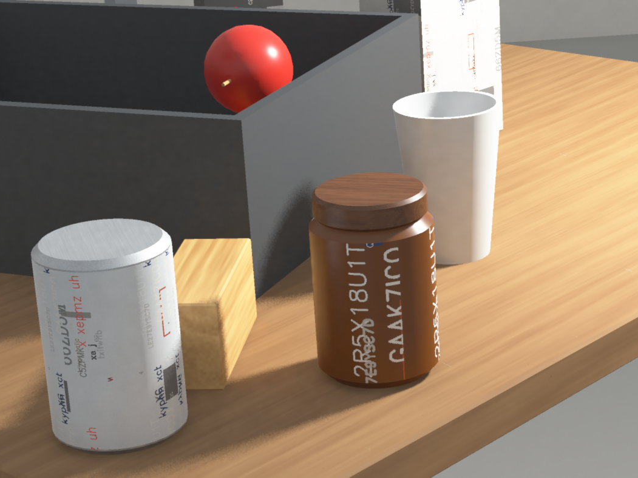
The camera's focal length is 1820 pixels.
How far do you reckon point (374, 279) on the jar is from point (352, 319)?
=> 2.8 cm
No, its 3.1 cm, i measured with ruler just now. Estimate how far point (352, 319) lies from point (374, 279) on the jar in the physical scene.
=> 3.1 cm
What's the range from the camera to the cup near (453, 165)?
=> 132.5 cm
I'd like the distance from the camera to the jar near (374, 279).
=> 112.3 cm
